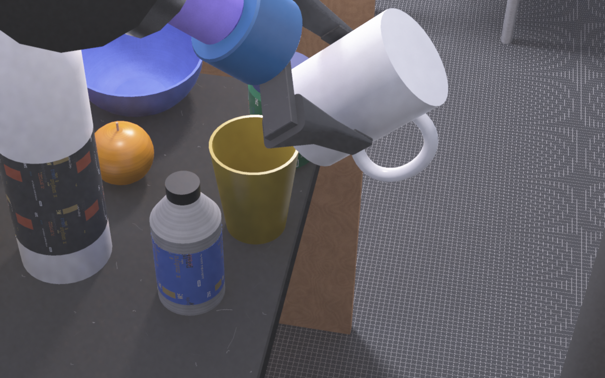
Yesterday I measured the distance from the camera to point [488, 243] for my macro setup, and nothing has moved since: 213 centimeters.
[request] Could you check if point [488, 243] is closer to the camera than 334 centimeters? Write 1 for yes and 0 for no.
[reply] 1
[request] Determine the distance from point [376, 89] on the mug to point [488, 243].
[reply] approximately 149 centimeters
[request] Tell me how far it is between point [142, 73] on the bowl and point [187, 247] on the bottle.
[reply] approximately 38 centimeters
